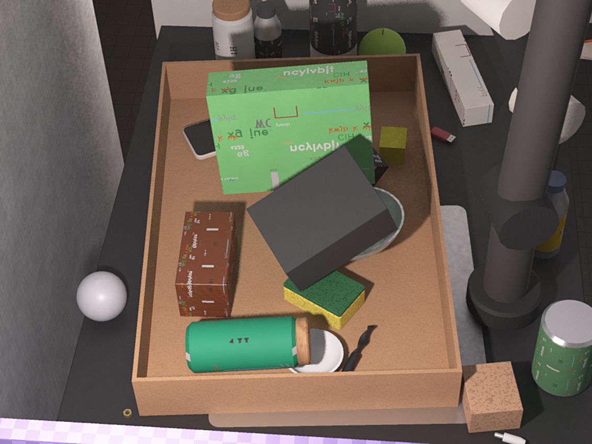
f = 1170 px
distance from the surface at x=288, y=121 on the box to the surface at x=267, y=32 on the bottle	0.32 metres
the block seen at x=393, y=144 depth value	1.74 metres
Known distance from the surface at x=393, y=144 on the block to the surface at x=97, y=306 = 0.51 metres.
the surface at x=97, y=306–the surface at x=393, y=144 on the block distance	0.51 metres
